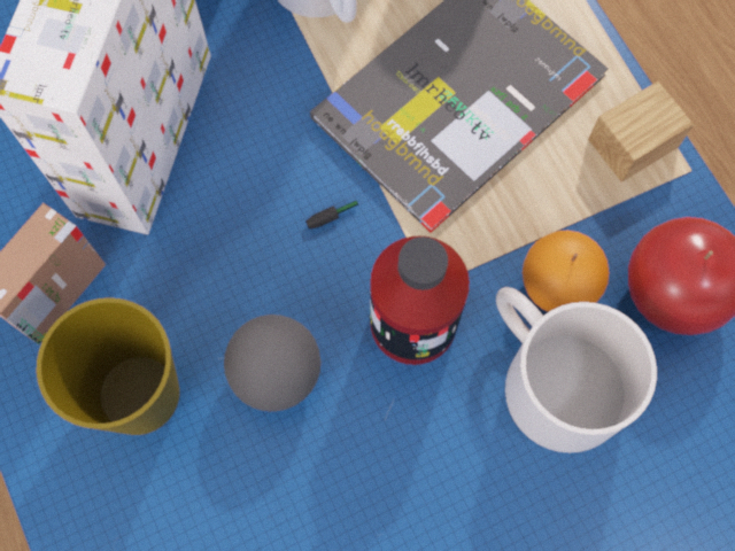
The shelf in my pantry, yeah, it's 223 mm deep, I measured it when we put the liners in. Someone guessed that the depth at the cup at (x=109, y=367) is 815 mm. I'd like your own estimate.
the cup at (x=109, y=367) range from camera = 702 mm
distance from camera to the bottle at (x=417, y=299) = 606 mm
